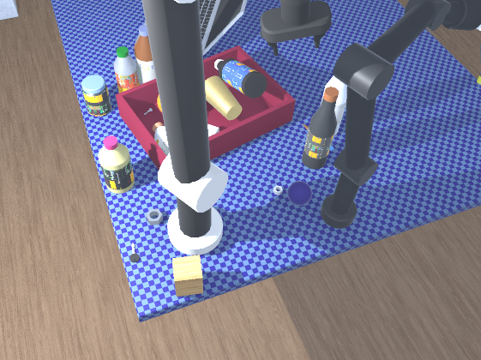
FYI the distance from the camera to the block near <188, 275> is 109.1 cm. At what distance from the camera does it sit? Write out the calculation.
Depth = 109.1 cm (given)
There's nothing to calculate: the depth is 109.1 cm.
